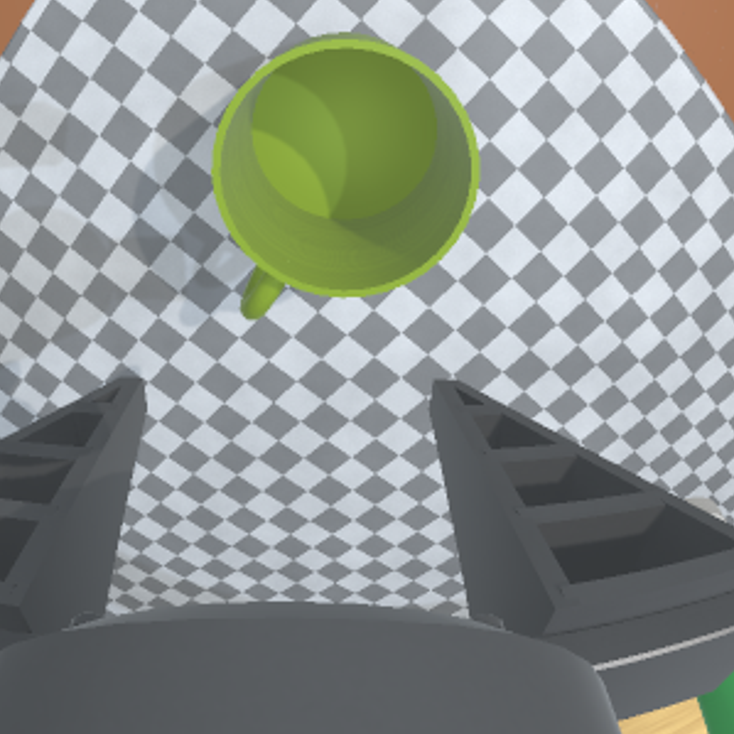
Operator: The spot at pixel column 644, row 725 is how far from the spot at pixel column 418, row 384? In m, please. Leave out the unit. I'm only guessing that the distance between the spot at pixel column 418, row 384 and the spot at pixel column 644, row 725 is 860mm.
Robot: 0.44
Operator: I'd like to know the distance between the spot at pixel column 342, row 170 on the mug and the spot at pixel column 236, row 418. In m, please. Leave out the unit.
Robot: 0.162
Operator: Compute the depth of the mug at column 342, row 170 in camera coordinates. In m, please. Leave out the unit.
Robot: 0.268
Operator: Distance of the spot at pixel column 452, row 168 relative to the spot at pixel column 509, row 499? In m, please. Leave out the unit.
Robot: 0.173
